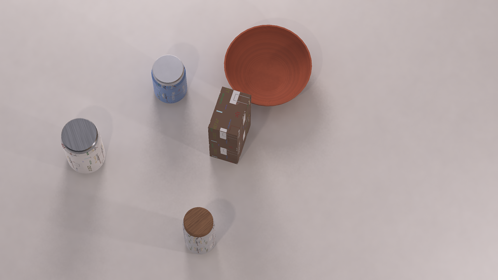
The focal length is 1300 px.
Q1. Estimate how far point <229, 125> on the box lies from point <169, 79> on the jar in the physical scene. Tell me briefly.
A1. roughly 0.18 m

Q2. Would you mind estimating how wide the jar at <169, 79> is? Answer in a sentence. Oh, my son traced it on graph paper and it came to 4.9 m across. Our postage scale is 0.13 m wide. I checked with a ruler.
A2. About 0.07 m, going by the photo. Is 4.9 m a typo?

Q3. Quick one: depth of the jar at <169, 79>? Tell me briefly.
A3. Somewhere near 2.52 m.

